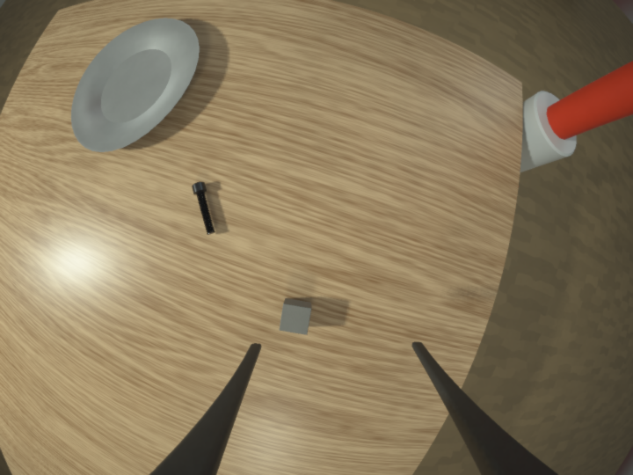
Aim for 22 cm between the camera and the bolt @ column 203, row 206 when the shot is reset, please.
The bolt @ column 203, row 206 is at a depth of 22.3 cm.
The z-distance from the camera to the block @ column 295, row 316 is 21.1 cm.
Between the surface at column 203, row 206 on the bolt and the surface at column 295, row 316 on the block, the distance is 12.1 cm.
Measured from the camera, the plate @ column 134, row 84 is 22.8 cm away.
